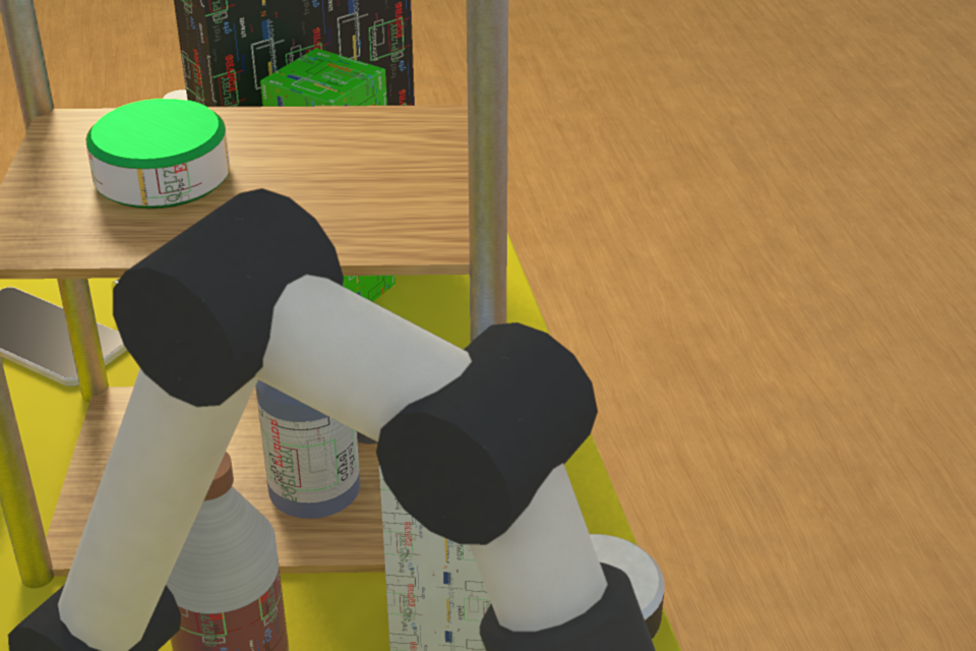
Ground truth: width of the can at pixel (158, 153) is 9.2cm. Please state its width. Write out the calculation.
True size = 9.2 cm (your figure)
No estimate is needed, so the answer is 9.2 cm.
